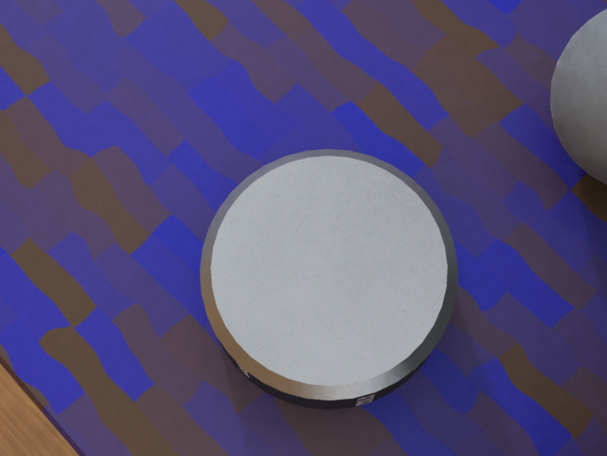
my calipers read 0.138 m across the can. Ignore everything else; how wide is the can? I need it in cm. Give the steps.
Real size = 13.8 cm, as given
Answer: 13.8 cm
